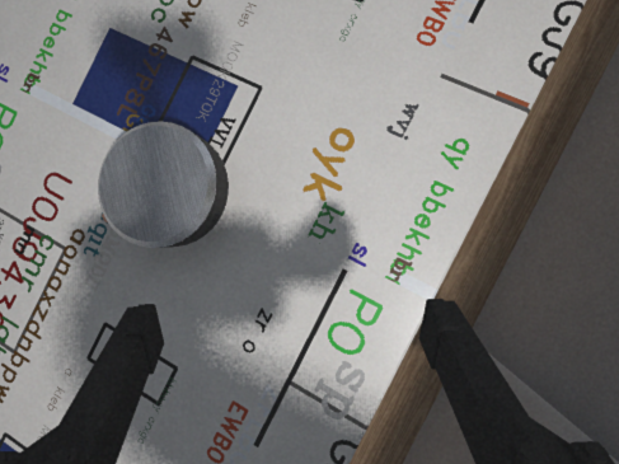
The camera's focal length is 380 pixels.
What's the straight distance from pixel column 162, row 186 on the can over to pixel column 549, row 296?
76.2cm
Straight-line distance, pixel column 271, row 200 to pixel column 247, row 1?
15.1cm
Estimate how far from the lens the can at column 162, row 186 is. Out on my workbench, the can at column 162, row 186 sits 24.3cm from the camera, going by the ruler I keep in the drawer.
24.3cm
